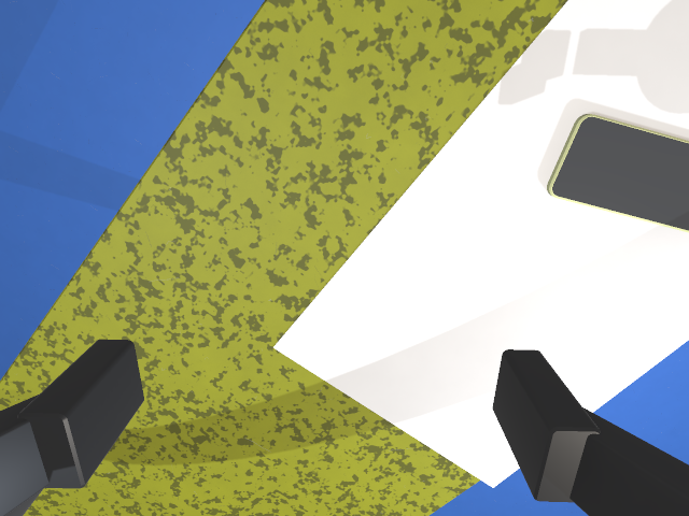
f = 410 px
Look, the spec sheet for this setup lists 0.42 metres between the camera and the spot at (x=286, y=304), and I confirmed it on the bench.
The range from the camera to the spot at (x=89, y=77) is 1.069 metres.
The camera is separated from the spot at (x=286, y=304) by 0.42 metres.
